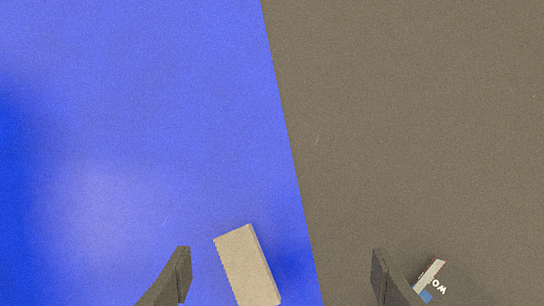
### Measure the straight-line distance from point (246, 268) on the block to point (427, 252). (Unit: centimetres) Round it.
About 15 centimetres.

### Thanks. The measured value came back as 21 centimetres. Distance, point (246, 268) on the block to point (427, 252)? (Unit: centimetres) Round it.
21 centimetres.

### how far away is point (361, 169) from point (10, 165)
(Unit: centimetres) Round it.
About 44 centimetres.

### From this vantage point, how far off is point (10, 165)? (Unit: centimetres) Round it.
About 46 centimetres.

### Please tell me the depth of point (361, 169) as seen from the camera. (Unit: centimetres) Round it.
About 44 centimetres.

